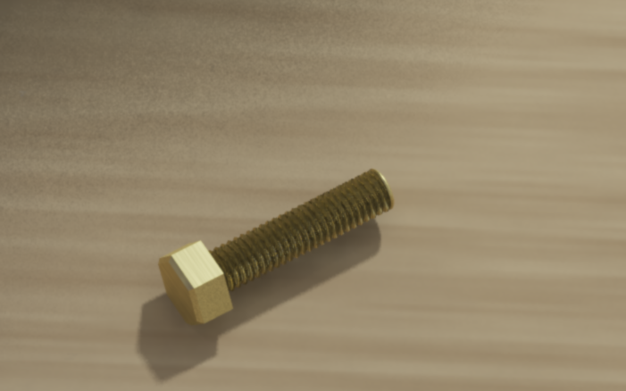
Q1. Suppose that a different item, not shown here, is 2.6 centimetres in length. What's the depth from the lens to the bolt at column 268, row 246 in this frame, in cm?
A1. 48 centimetres.

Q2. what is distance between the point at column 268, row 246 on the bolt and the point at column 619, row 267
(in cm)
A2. 6 centimetres.

